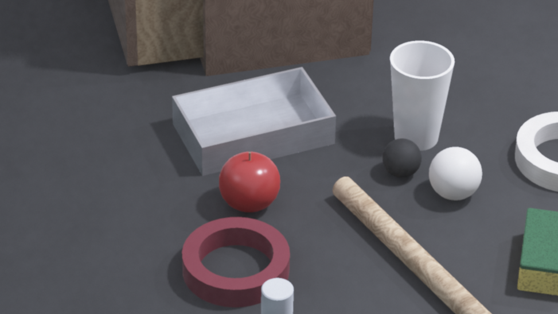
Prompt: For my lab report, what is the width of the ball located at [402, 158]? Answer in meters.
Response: 0.04 meters.

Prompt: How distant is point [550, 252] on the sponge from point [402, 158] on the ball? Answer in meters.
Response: 0.21 meters.

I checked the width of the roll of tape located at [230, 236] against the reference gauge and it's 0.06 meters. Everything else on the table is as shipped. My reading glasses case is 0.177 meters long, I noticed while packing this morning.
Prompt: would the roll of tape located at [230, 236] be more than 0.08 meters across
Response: No.

